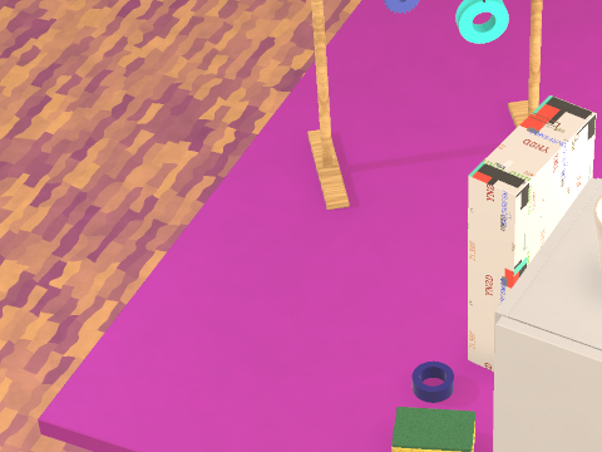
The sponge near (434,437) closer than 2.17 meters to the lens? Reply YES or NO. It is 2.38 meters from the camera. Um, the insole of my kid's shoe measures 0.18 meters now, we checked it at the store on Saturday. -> NO
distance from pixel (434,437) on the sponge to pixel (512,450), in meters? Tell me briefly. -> I get 0.18 meters.
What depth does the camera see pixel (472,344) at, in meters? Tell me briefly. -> 2.51 meters from the camera.
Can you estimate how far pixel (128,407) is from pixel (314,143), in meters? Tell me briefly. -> It comes to 0.59 meters.
